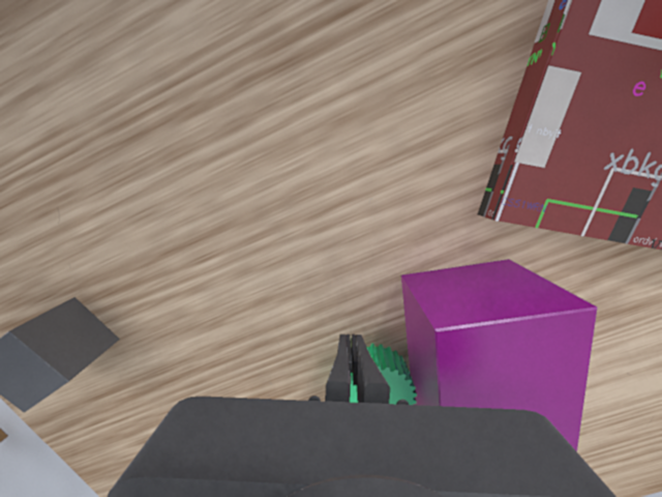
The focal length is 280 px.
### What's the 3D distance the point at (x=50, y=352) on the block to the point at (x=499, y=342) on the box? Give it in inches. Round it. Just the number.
9

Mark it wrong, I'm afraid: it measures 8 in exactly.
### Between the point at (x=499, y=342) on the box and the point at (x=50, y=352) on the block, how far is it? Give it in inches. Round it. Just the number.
8

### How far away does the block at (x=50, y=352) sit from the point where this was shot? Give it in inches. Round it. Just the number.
5

